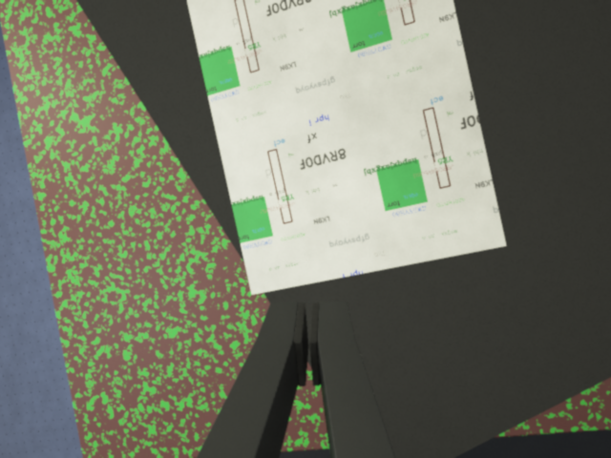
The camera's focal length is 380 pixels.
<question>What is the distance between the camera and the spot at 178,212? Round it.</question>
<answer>34cm</answer>
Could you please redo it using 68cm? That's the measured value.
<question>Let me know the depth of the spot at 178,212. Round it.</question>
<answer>68cm</answer>
